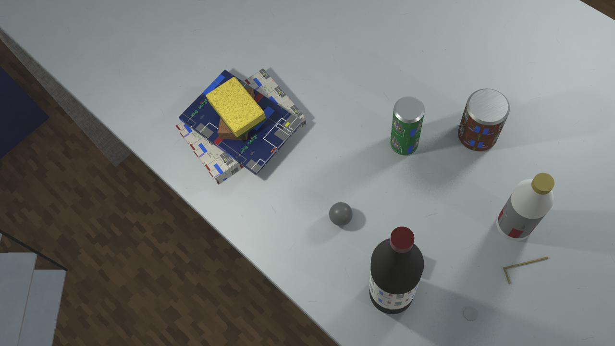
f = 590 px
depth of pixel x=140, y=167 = 216 cm
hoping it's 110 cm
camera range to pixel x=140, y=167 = 216 cm
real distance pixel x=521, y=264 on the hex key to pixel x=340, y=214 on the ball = 32 cm
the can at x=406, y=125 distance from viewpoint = 102 cm
